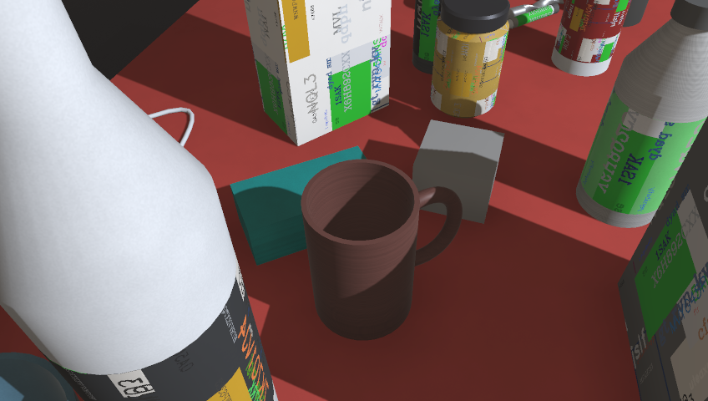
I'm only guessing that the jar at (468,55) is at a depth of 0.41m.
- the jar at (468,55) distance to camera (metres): 0.46
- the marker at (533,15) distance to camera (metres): 0.62
